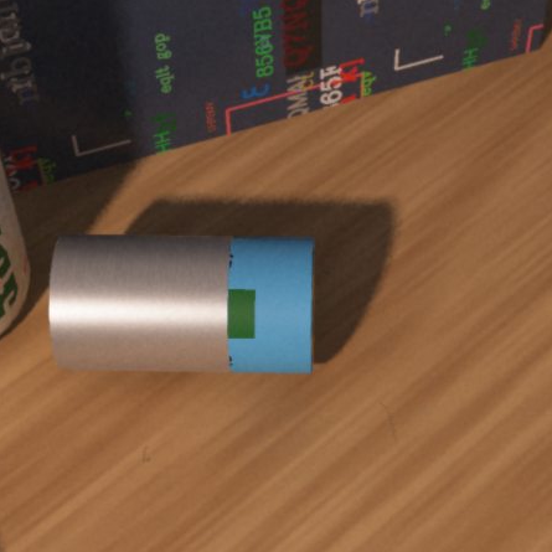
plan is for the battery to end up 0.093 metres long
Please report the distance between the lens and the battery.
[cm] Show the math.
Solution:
Real span ≈ 6.1 cm
Opposite edges: (48, 301), (314, 305)
Apparent span = √((314 − 48)² + (305 − 301)²) = 266 px
Focal length ≈ 1330 px
Depth = focal length × real span / apparent span = 1330 × 6.1 / 266 = 30.5 cm
